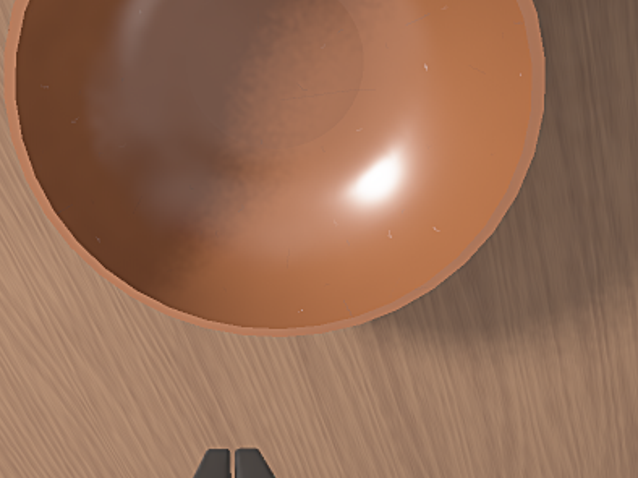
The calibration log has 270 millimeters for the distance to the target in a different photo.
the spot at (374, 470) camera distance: 340 millimeters
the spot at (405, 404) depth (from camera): 321 millimeters
